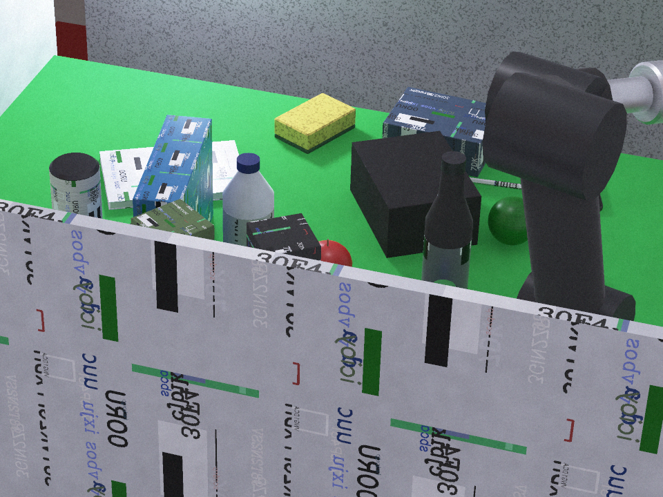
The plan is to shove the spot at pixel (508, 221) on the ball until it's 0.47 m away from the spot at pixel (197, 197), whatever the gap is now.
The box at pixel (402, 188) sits 2.44 m from the camera.
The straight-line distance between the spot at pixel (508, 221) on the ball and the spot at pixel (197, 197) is 0.42 m.
